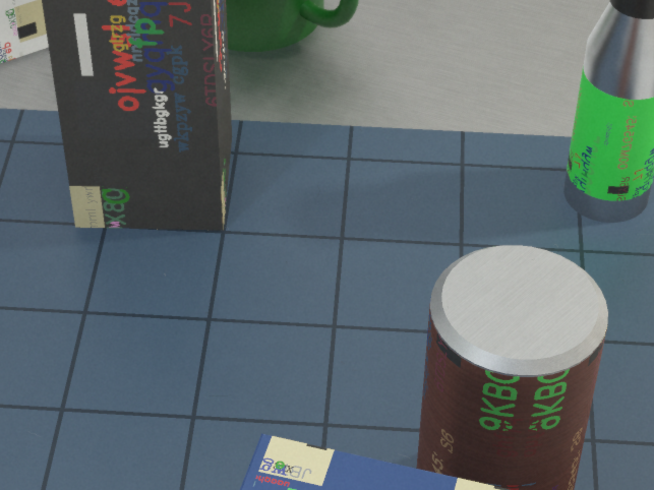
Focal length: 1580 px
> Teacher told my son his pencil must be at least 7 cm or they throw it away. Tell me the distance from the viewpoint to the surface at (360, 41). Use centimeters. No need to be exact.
89 cm.
